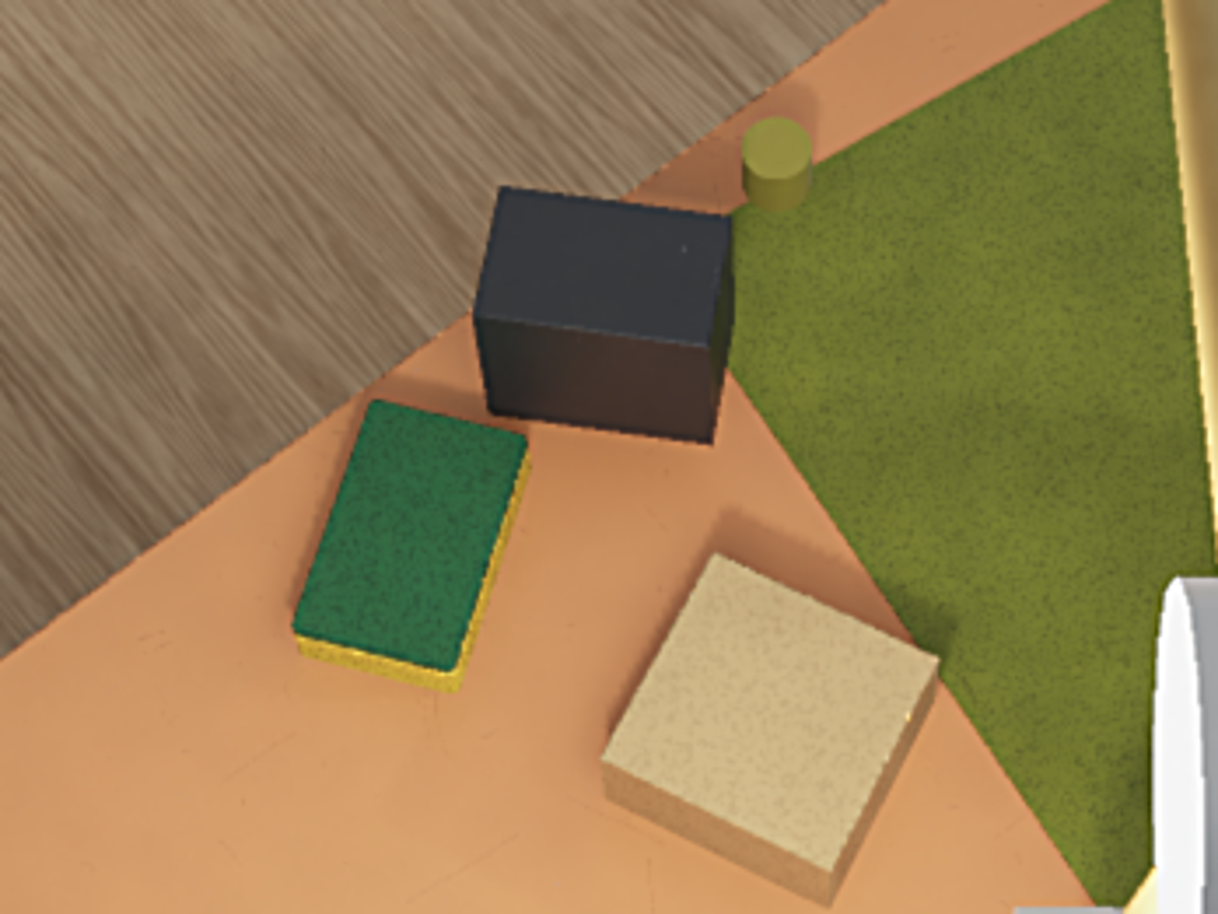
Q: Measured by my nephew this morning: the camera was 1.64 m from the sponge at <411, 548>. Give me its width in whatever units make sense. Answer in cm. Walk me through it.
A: Depth = 164.0 cm (as stated)
Endpoints: (329, 518), (495, 572)
Size in pixels = √((495 - 329)² + (572 - 518)²) = 175 px
Focal length ≈ 3560 px
Physical size = depth · size in pixels / focal length = 164.0 · 175 / 3560 = 8.1 cm
